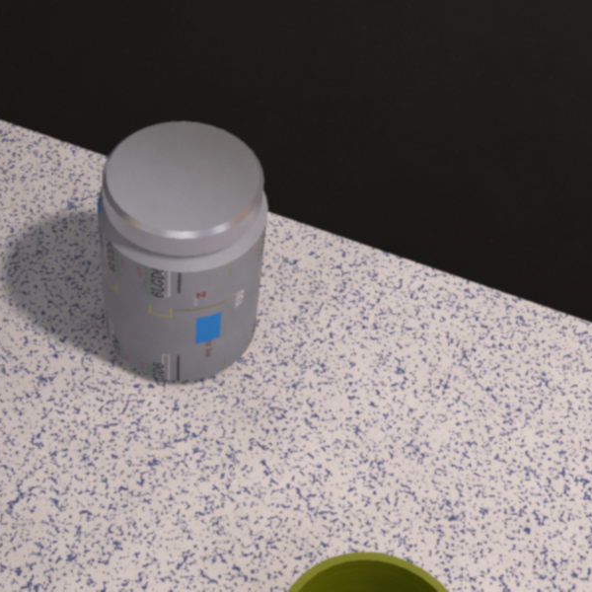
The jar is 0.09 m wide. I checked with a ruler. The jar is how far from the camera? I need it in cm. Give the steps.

Physical size ≈ 9.0 cm (given)
Edges: (99, 242), (261, 259)
Apparent size = √((261 − 99)² + (259 − 242)²) = 163 px
Focal length ≈ 1100 px
Depth = focal length × physical size / apparent size = 1100 × 9.0 / 163 = 60.7 cm
